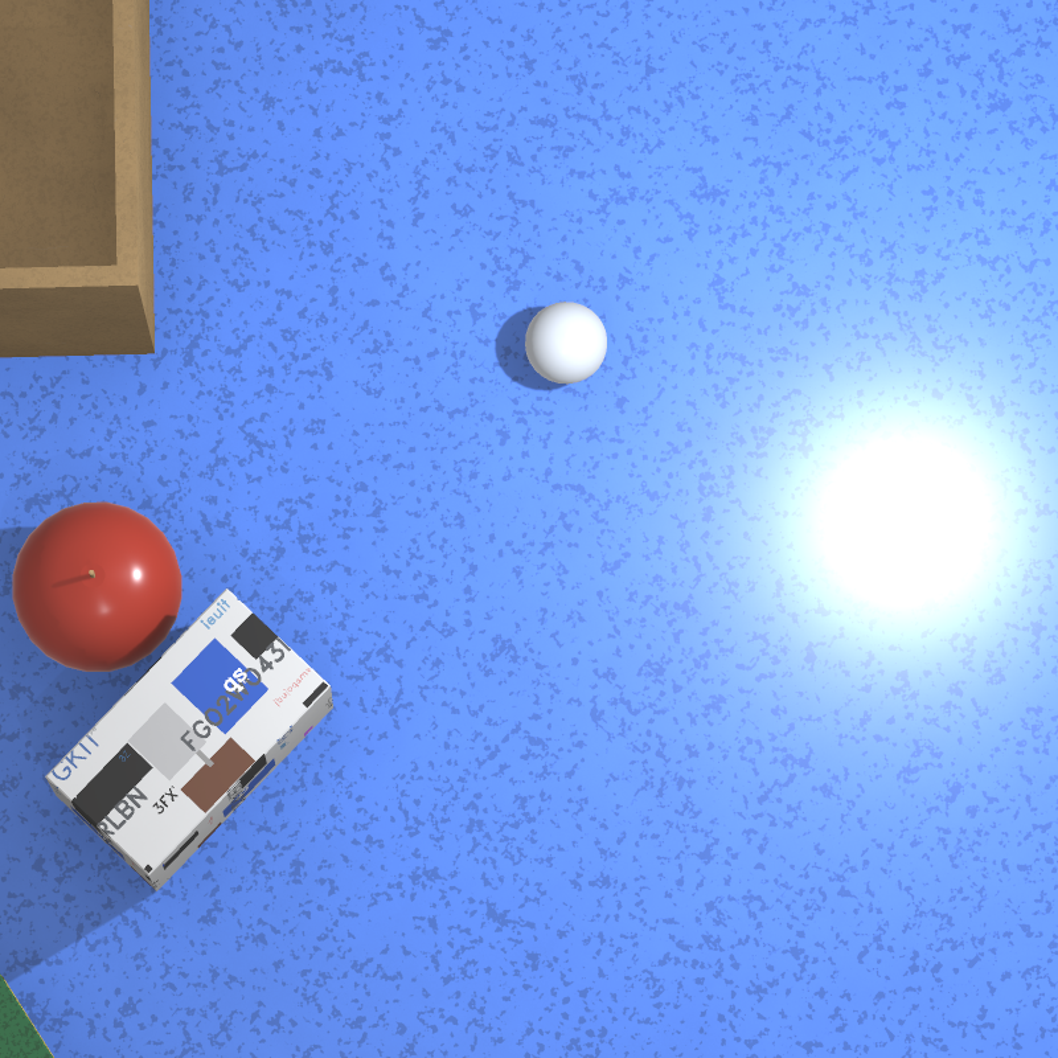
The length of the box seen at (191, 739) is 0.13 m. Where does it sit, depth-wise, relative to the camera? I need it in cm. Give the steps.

Real size ≈ 13.0 cm (from the question)
Edges: (99, 835), (283, 643)
Size in pixels = √((283 − 99)² + (835 − 643)²) = 266 px
Focal length ≈ 5680 px
Distance from the camera = focal length × real size ÷ size in pixels = 5680 × 13.0 ÷ 266 = 277.6 cm
